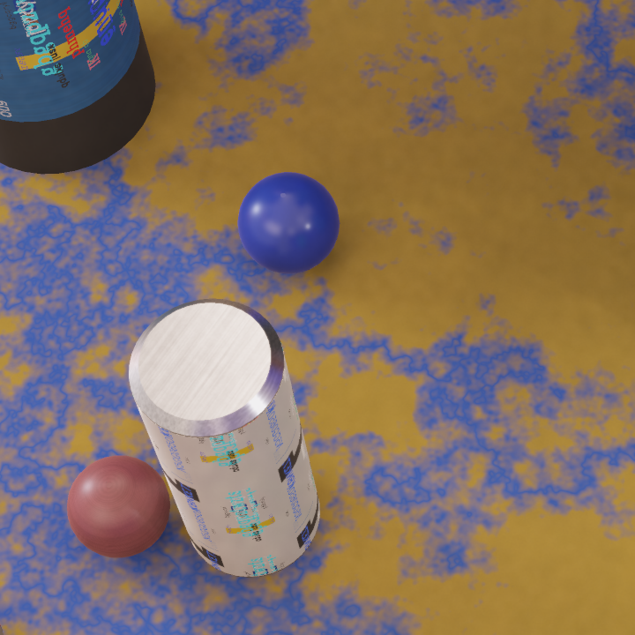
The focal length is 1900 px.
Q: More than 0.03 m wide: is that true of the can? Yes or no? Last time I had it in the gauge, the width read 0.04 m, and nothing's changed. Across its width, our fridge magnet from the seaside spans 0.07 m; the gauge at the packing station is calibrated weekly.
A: Yes.
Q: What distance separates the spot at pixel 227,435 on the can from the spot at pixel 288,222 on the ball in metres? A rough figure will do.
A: Approximately 0.13 m.
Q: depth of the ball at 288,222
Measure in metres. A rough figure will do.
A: Approximately 0.6 m.
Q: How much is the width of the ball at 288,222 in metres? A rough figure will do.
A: Approximately 0.03 m.
